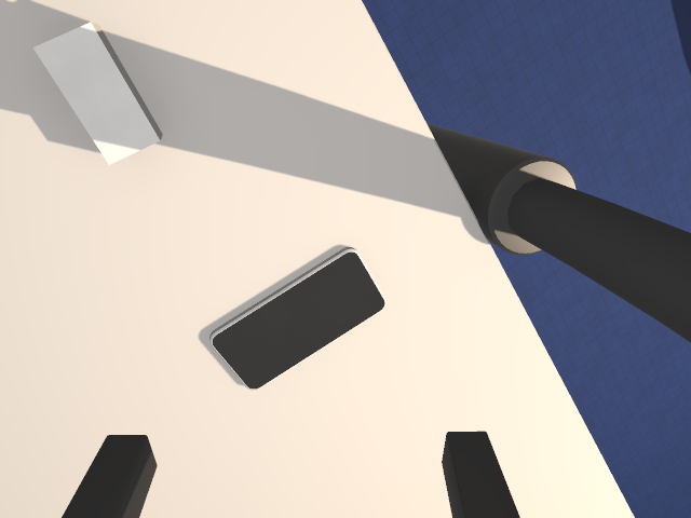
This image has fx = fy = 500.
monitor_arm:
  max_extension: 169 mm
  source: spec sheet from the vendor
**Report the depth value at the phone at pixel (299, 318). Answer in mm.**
431 mm.

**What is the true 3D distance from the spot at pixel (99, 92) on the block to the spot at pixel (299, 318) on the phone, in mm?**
226 mm.

